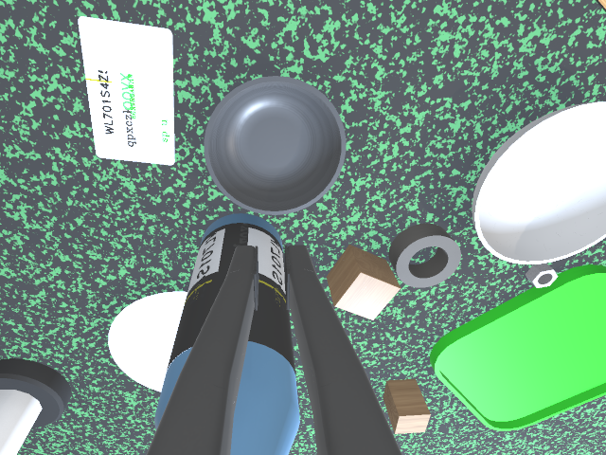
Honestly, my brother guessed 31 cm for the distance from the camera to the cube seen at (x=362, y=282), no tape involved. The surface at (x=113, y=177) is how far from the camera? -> Close to 24 cm.
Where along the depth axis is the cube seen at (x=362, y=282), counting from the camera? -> Estimated at 27 cm.
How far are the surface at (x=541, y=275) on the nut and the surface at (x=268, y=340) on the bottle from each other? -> I get 27 cm.
